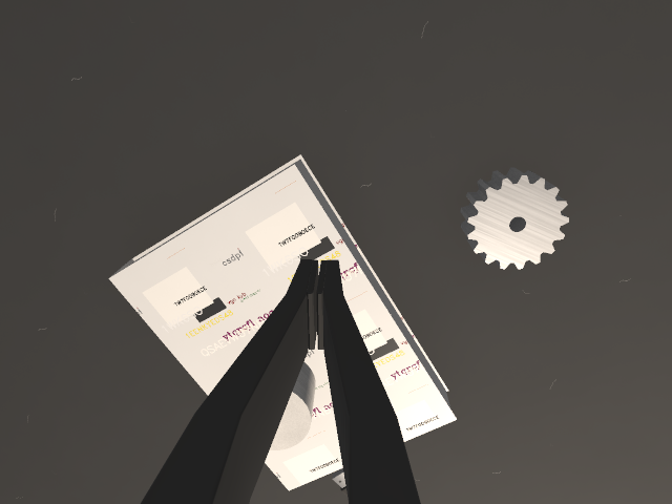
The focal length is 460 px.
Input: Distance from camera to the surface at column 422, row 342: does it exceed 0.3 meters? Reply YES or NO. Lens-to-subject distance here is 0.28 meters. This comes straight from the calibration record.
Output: NO
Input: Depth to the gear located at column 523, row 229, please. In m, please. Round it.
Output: 0.23 meters
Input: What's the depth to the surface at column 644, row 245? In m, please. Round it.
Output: 0.25 meters
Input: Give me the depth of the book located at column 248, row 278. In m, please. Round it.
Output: 0.24 meters
